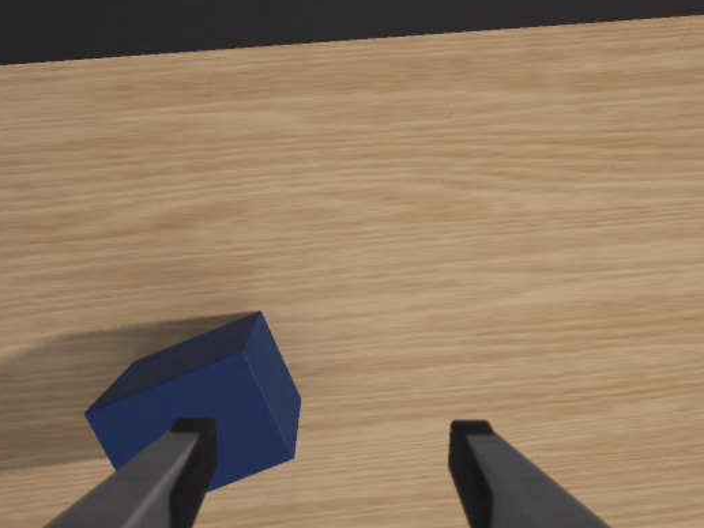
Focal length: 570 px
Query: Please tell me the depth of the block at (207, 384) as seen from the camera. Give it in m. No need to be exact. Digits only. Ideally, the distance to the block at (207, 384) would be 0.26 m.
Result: 0.2
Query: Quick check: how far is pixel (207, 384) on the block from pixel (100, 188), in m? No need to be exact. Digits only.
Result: 0.1
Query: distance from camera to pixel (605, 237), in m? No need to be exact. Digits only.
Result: 0.26
